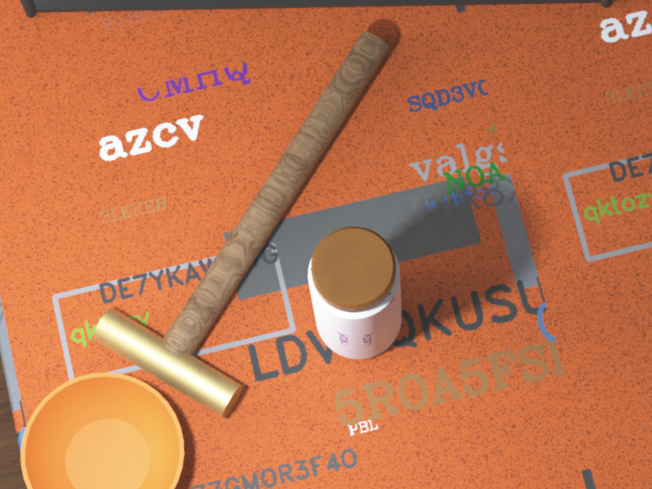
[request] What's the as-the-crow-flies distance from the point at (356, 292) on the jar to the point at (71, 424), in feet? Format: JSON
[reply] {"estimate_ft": 0.8}
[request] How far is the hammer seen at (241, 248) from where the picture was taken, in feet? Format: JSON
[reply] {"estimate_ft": 5.6}
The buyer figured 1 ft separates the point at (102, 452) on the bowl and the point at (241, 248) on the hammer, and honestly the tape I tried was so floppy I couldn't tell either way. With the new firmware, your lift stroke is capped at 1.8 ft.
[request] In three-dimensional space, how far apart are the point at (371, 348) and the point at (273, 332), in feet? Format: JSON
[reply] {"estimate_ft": 0.3}
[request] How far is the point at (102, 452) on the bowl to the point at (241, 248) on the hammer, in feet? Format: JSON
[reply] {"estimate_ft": 0.6}
